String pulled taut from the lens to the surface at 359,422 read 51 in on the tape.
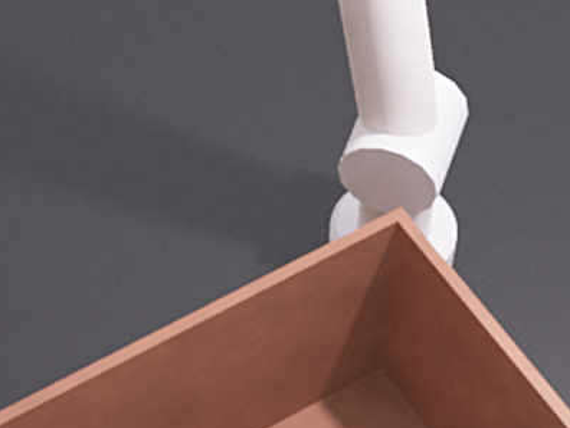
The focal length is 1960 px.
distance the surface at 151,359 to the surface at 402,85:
9 in
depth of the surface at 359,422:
51 in
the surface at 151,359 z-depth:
44.9 in
